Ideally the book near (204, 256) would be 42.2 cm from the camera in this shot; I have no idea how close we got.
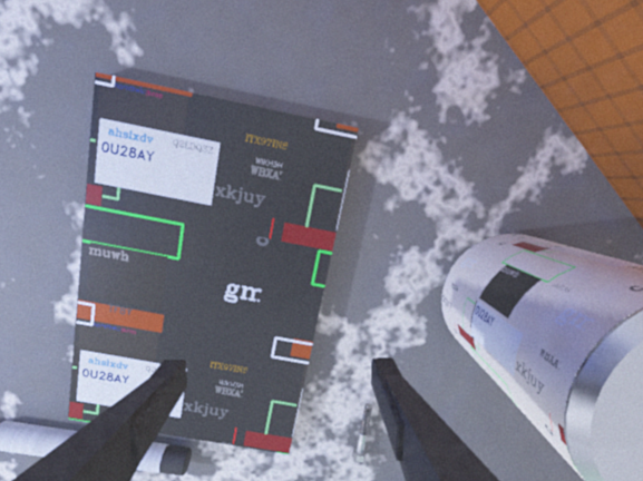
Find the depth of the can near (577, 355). Measured from the camera, the can near (577, 355) is 10.4 cm away.
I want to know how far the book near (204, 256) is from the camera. Seen from the camera, the book near (204, 256) lies at a depth of 19.1 cm.
